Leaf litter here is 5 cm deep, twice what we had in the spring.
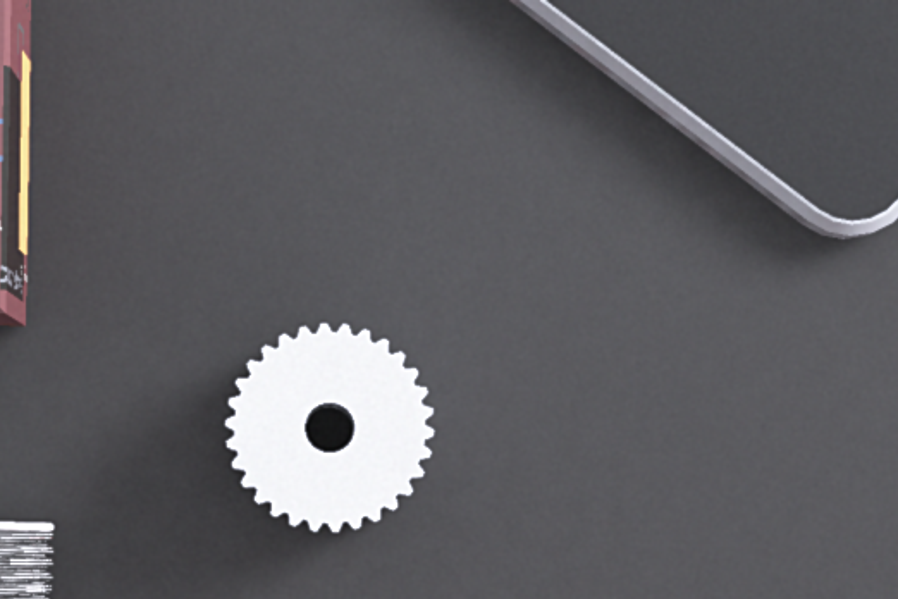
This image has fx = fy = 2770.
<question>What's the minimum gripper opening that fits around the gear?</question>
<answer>2.8 cm</answer>
